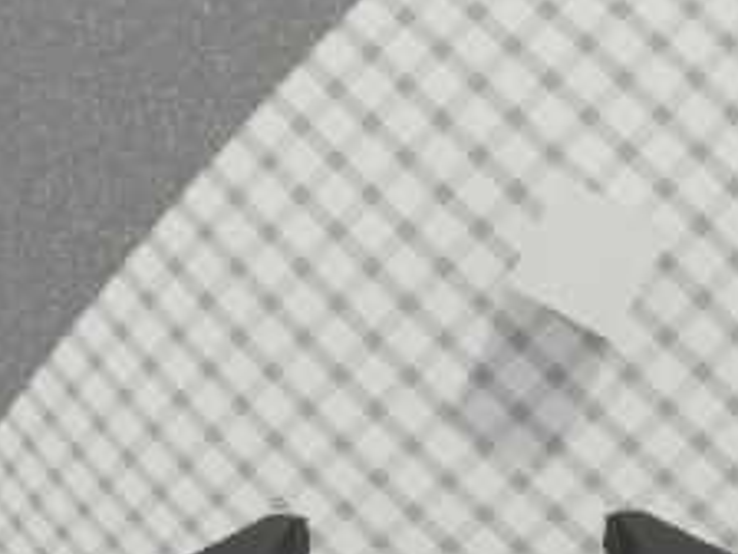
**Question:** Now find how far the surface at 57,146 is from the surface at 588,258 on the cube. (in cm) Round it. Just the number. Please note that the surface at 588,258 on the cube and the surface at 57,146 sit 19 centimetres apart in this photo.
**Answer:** 19

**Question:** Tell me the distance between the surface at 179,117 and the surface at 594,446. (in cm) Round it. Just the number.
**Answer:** 17

